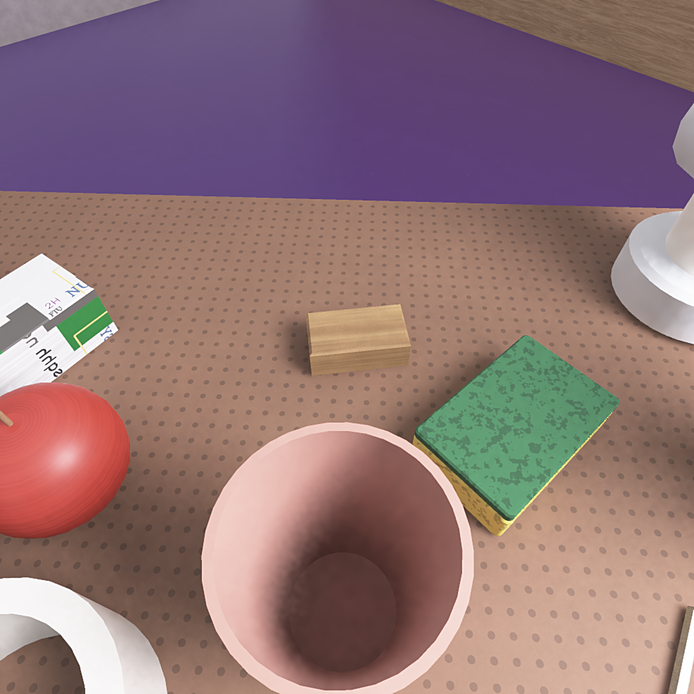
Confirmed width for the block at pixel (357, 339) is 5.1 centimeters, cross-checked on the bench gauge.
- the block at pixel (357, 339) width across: 5.1 centimeters
